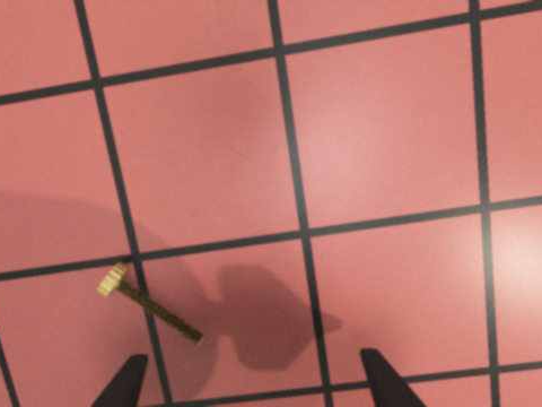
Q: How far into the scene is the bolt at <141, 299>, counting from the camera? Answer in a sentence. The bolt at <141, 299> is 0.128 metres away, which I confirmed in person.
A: The bolt at <141, 299> is at a depth of 0.128 metres.
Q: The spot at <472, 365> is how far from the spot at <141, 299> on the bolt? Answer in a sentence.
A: The straight-line distance between the spot at <141, 299> on the bolt and the spot at <472, 365> is 0.119 metres.
